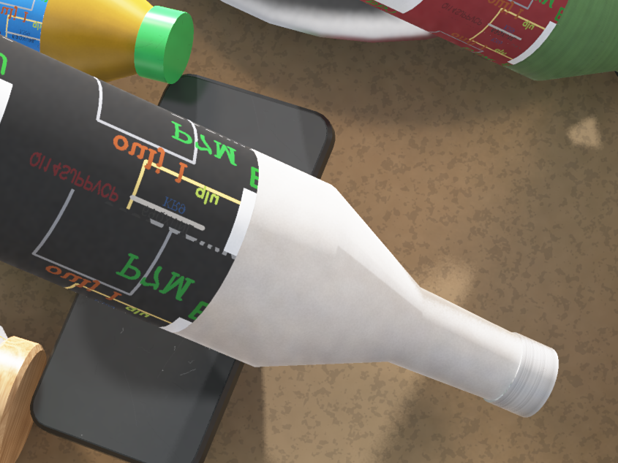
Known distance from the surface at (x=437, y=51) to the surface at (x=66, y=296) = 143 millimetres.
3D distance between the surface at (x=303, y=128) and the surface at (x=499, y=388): 97 millimetres
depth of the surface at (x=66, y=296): 758 millimetres
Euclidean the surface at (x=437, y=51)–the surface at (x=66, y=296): 143 millimetres
